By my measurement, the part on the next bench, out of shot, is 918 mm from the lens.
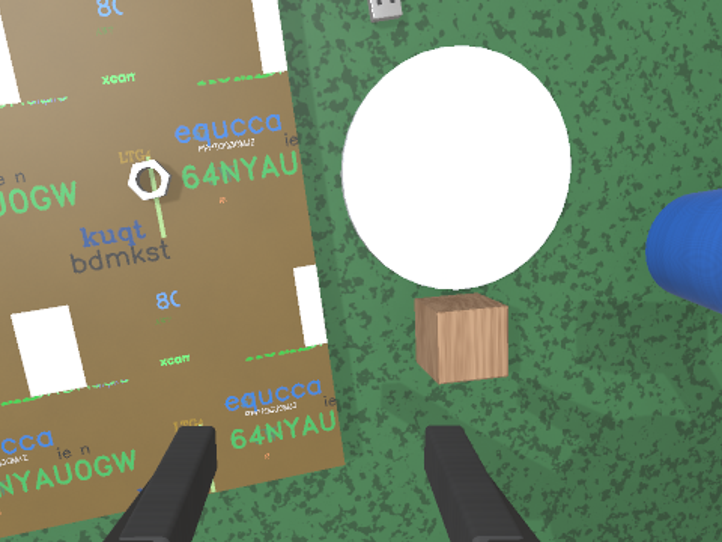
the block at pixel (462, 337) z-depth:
203 mm
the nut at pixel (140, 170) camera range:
175 mm
